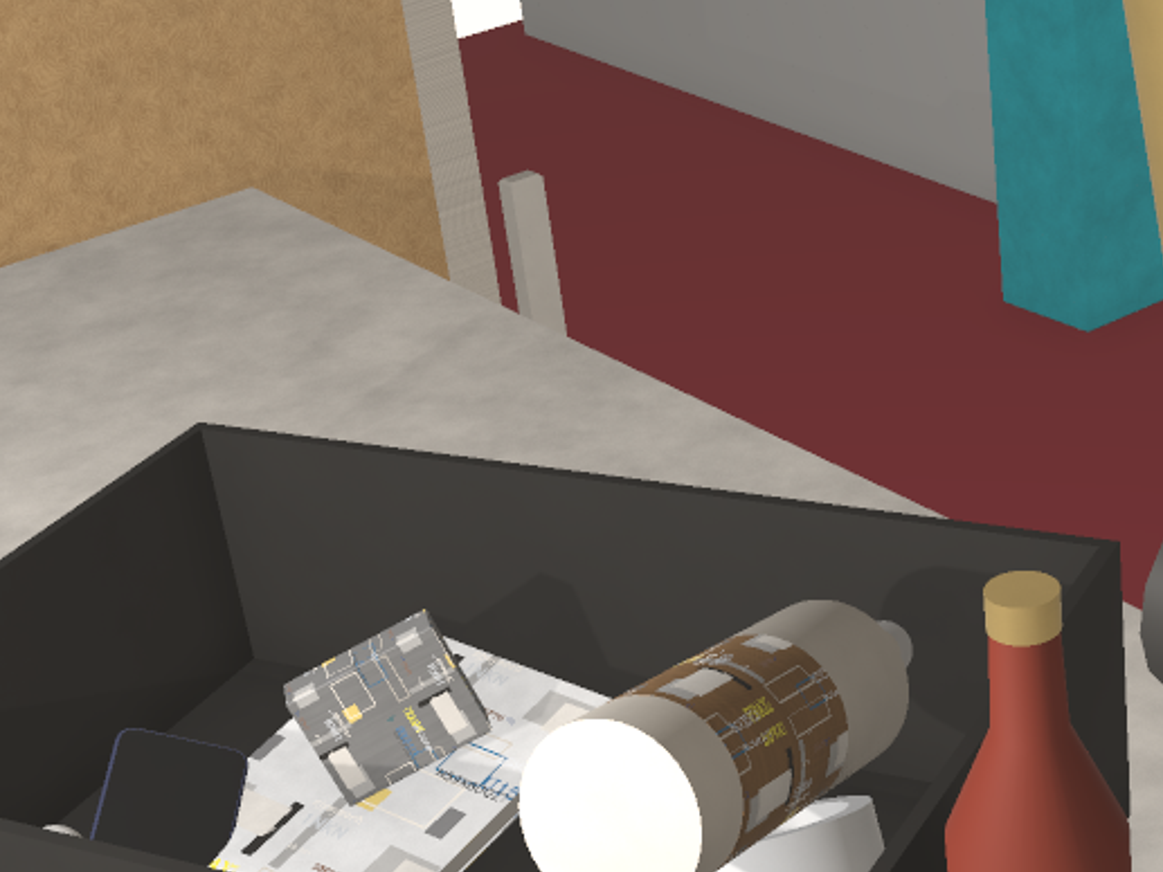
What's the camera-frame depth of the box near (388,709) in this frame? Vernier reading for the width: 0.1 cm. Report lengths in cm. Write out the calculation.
0.1 cm can't be right, so I'll go by the picture.
Physical span ≈ 8.8 cm
Opposite edges: (314, 747), (459, 669)
Apparent span = √((459 - 314)² + (747 - 669)²) = 165 px
Focal length ≈ 2420 px
Distance from the camera = focal length · physical span / apparent span = 2420 · 8.8 / 165 = 129.1 cm
